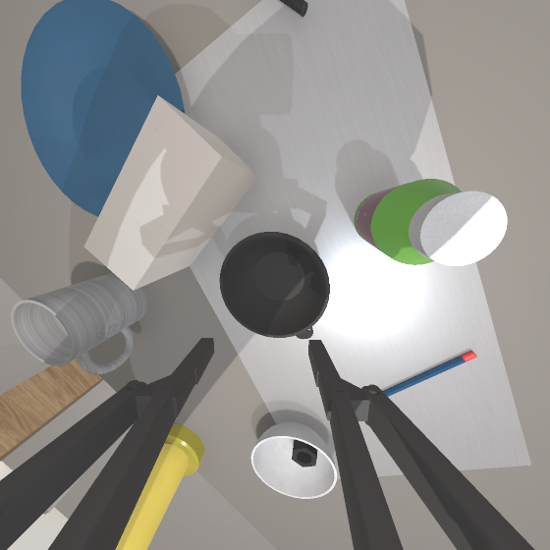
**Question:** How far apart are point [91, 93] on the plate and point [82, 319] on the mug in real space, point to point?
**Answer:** 23.1 cm

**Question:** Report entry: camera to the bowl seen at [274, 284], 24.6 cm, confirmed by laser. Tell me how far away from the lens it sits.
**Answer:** 24.6 cm

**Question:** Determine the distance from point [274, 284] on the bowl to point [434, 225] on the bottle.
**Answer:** 17.3 cm

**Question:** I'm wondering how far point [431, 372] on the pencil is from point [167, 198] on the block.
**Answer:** 31 cm

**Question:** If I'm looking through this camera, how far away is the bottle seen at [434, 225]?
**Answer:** 9 cm

